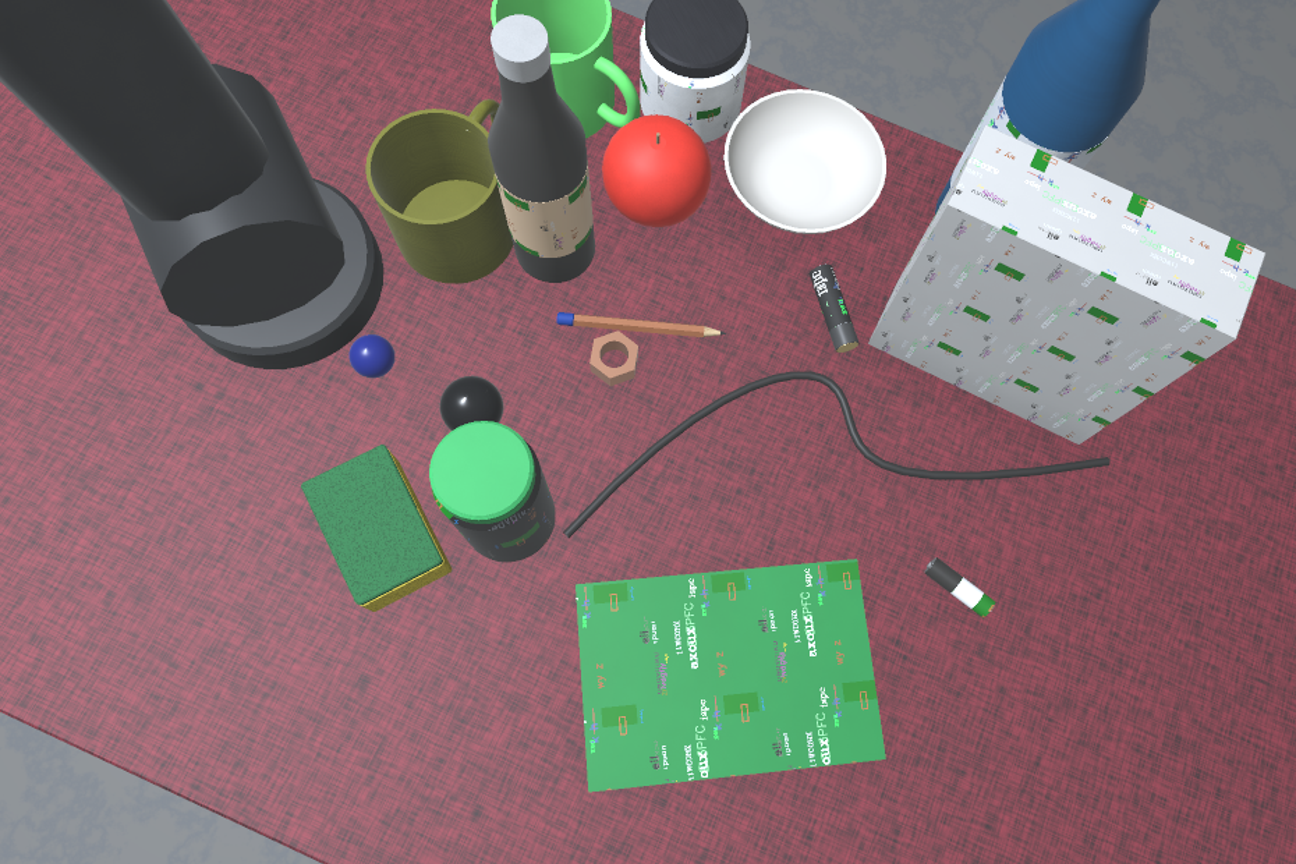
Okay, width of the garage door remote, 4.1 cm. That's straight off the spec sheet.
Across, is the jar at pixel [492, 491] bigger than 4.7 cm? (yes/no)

yes

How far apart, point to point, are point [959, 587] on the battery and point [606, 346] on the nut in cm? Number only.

30

